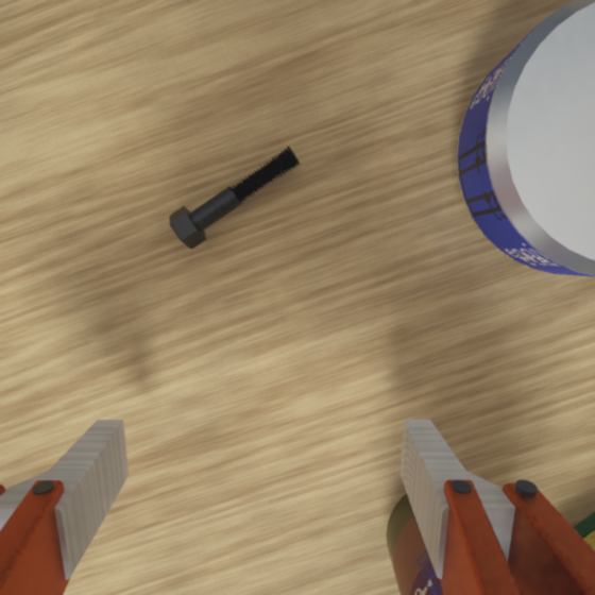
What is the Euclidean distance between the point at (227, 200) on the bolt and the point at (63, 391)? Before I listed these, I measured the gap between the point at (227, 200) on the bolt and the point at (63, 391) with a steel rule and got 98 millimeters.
98 millimeters.
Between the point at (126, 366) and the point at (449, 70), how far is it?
162 millimeters.
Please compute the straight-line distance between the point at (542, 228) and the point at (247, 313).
103 millimeters.
